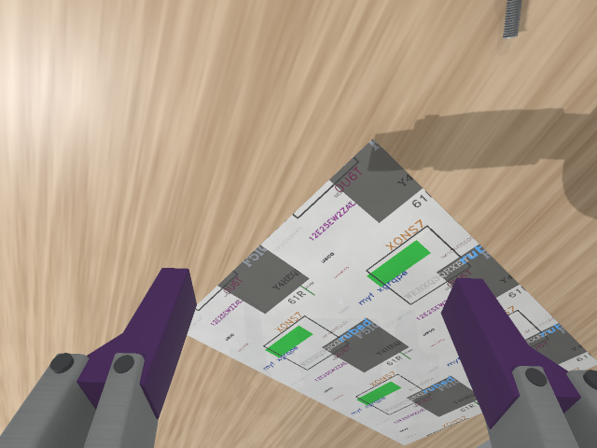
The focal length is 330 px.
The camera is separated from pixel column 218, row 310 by 0.254 metres.
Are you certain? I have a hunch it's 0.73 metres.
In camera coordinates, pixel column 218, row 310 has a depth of 0.254 metres.
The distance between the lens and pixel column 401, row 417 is 0.34 metres.
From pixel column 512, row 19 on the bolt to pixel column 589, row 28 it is 0.041 metres.
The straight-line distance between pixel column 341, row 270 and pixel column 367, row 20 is 0.148 metres.
